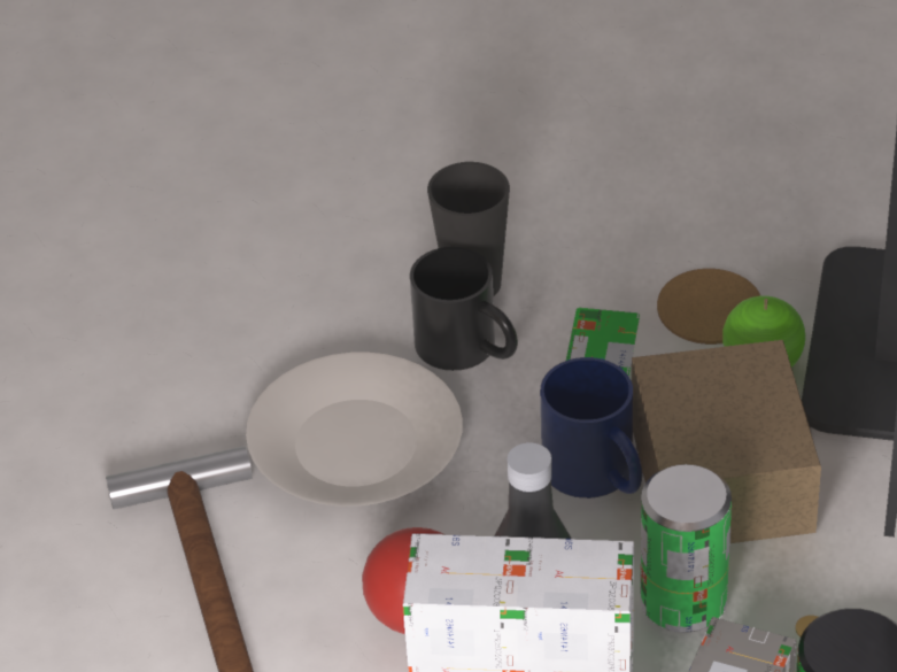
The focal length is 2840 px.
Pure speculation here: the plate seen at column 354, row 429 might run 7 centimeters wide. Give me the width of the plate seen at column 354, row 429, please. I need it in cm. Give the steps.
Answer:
Depth ≈ 225.9 cm
Edges: (247, 429), (461, 429)
Apparent span = 461 − 247 = 214 px
Physical span = depth × apparent span ÷ focal length = 225.9 × 214 ÷ 2840 = 17.0 cm
